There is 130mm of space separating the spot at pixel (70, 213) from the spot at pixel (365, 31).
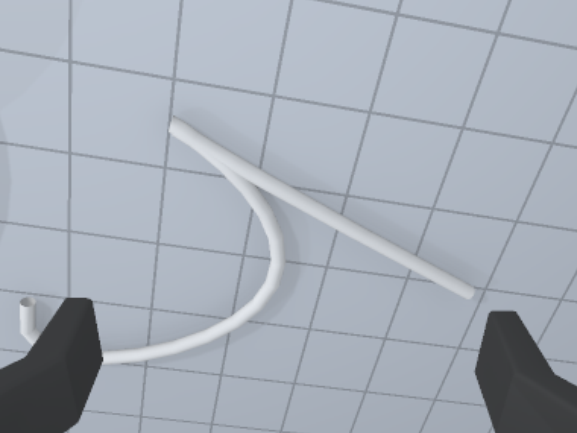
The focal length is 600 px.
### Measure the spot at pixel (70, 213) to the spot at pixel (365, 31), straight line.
A string stretched from the spot at pixel (70, 213) to the spot at pixel (365, 31) would measure 130mm.

